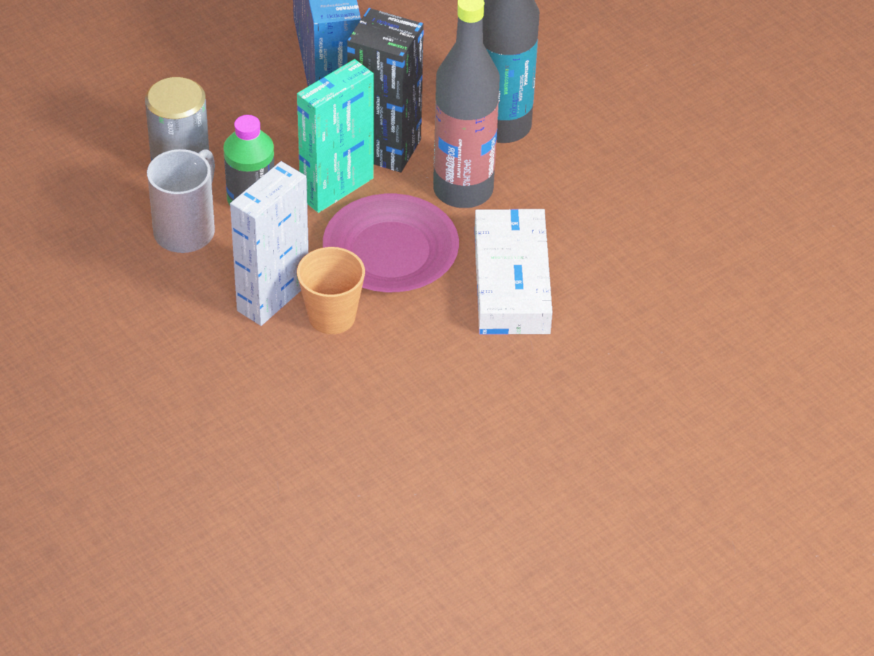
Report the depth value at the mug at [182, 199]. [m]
Approximately 2.8 m.
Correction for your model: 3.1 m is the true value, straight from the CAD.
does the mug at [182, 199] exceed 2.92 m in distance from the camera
Yes.
